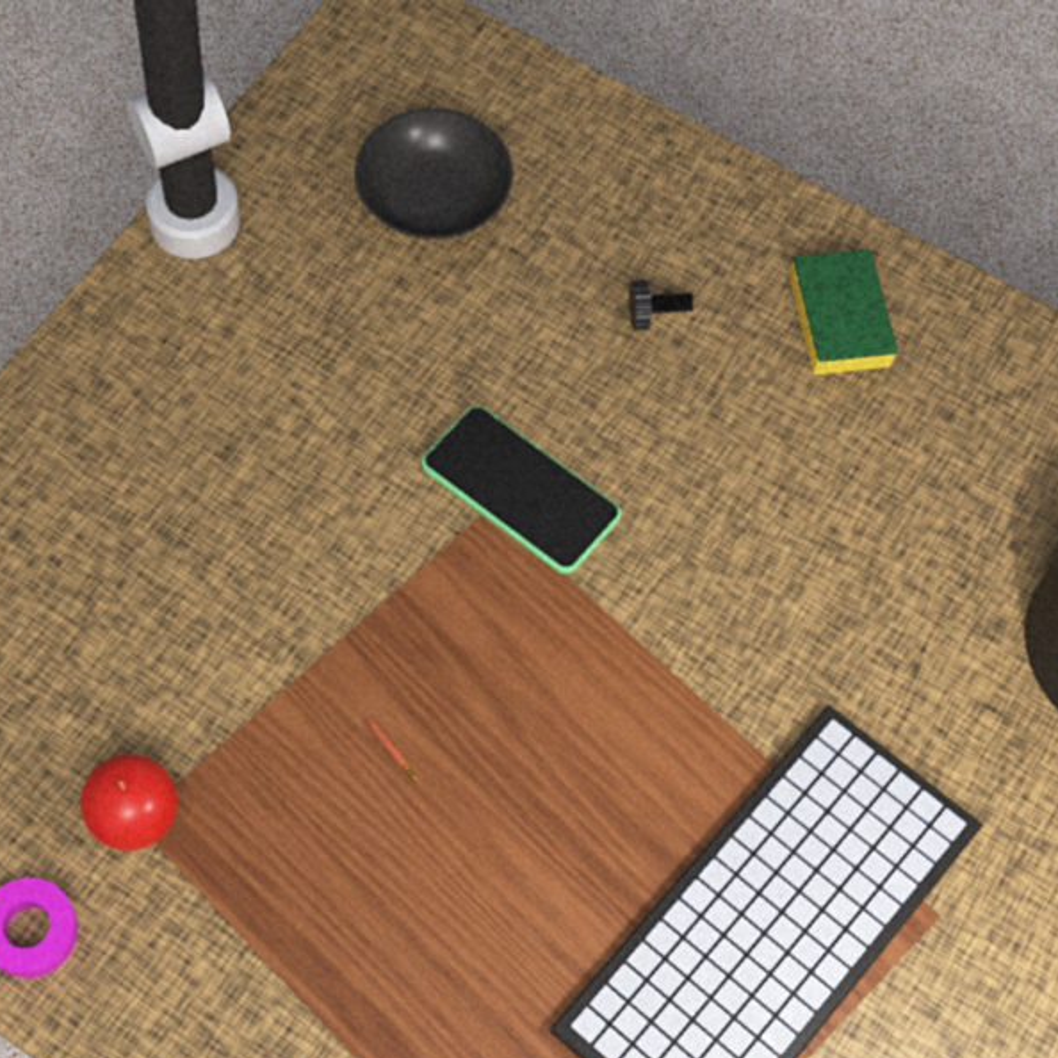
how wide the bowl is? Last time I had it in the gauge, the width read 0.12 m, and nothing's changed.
The stated value is 0.12 m.
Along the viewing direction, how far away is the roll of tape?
That's 1.23 m.
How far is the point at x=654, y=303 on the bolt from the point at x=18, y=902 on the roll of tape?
0.62 m
